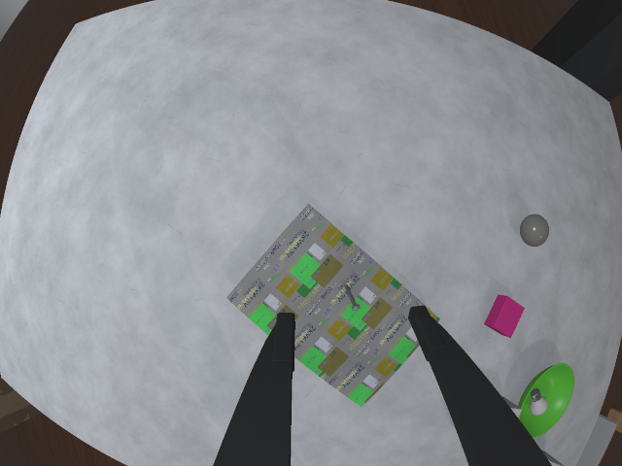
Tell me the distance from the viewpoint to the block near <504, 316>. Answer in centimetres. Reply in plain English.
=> Maybe 25.6 cm.
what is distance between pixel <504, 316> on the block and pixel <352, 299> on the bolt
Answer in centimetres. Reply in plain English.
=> The distance is about 18.4 cm.
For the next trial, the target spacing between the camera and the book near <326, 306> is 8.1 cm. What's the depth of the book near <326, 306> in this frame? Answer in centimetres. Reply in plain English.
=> Maybe 25.4 cm.
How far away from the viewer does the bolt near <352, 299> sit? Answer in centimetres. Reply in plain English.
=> 24.9 cm or so.
